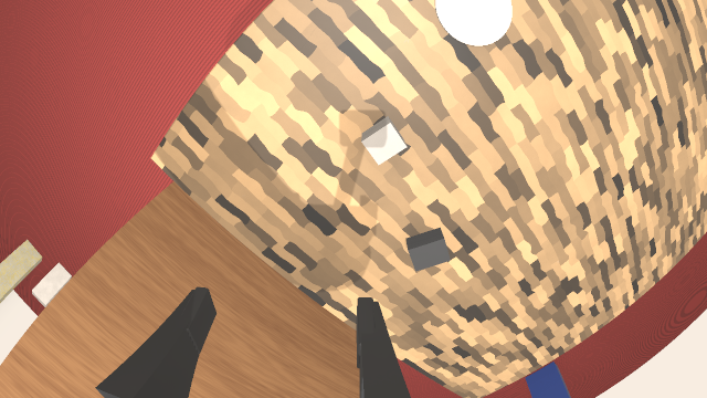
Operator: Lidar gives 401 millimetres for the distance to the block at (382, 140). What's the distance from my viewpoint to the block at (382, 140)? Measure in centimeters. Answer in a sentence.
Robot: The camera sees the block at (382, 140) at a depth of 40.1 centimetres.
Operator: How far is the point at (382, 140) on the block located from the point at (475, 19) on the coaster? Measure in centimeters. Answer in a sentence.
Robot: The straight-line distance between the point at (382, 140) on the block and the point at (475, 19) on the coaster is 21.3 centimetres.
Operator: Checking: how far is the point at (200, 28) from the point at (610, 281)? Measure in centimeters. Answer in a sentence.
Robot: A string stretched from the point at (200, 28) to the point at (610, 281) would measure 200.6 centimetres.
